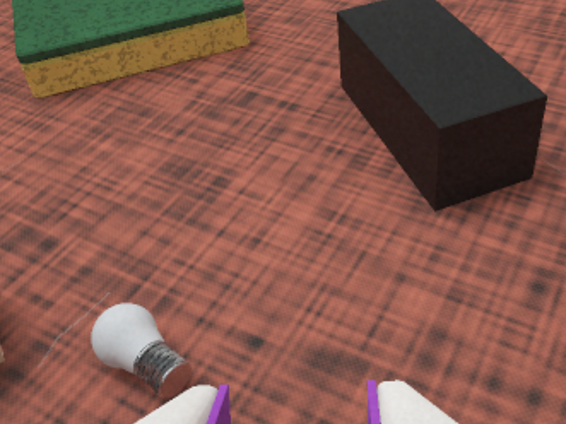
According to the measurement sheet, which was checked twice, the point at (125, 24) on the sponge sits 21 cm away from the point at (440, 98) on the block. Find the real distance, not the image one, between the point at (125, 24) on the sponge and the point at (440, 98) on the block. 21 cm
